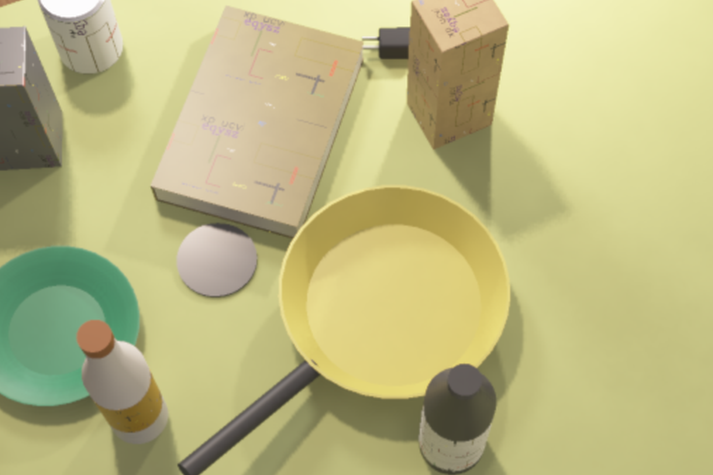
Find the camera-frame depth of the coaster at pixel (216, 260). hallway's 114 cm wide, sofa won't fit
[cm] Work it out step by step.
Actual size ≈ 8.3 cm
Edges: (182, 277), (252, 242)
Apparent size = √((252 - 182)² + (277 - 242)²) = 78 px
Focal length ≈ 1280 px
Depth = focal length · actual size / apparent size = 1280 · 8.3 / 78 = 136.2 cm
